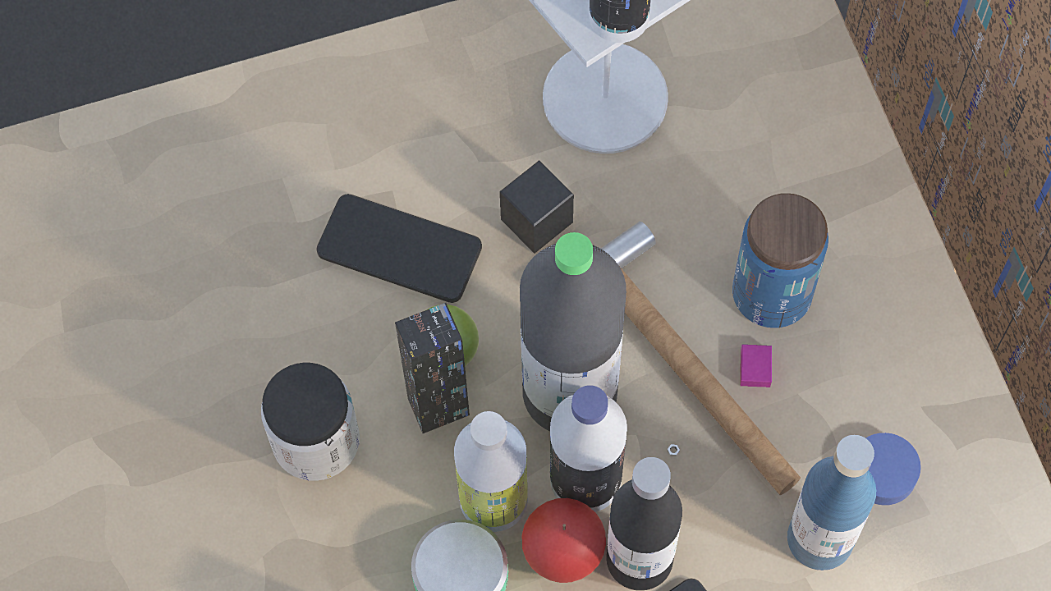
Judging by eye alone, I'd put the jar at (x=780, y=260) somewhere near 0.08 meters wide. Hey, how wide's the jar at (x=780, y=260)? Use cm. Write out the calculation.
Depth: about 186.2 cm
Opposite edges: (740, 249), (820, 271)
Size in the image = sqrt((820 - 740)^2 + (271 - 249)^2) = 83 px
Focal length: about 2100 px
Real size = depth * size in the image / focal length = 186.2 * 83 / 2100 = 7.4 cm
